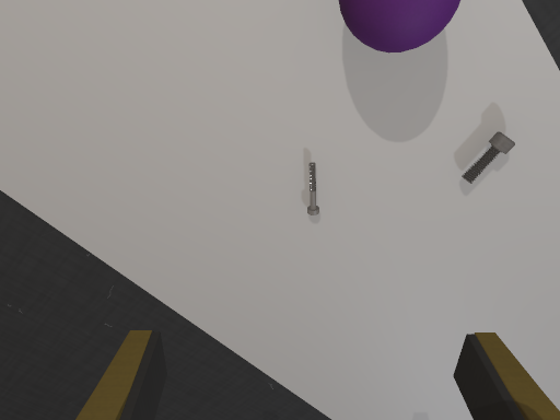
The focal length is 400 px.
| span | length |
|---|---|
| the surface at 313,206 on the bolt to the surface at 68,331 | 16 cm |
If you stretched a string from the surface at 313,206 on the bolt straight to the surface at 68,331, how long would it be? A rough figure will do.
16 cm
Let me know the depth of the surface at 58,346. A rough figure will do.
24 cm.
